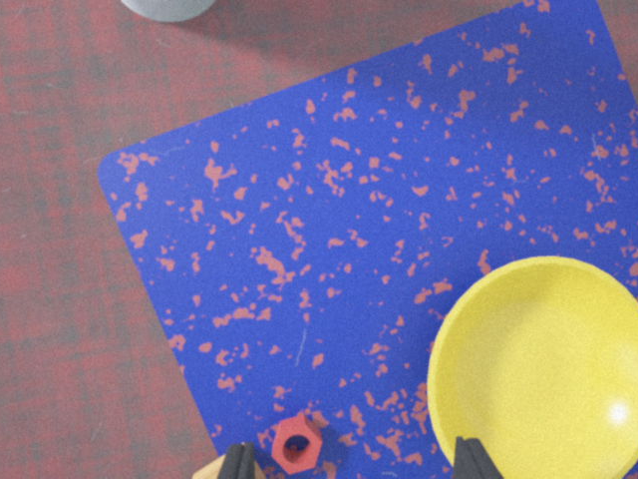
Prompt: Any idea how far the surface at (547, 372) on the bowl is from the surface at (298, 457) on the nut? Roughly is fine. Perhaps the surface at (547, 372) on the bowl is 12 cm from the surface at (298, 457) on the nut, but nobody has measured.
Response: 13 cm.

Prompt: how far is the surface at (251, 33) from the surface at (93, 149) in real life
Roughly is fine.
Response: 9 cm.

